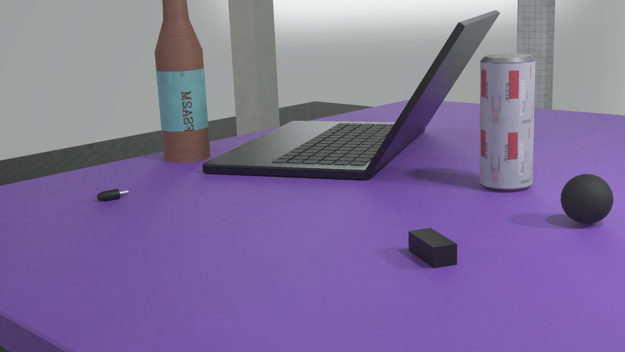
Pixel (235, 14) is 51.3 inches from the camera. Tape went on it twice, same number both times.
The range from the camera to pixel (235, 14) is 51.3 inches.
